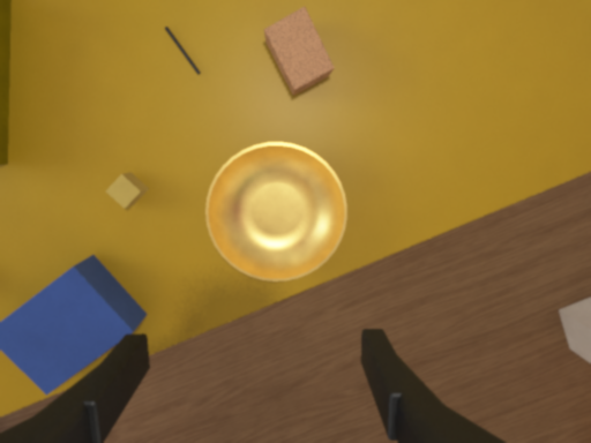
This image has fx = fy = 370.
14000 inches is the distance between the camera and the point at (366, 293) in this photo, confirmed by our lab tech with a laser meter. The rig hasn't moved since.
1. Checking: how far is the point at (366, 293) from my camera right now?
14000 inches can't be right. It looks like about 51.4 inches.
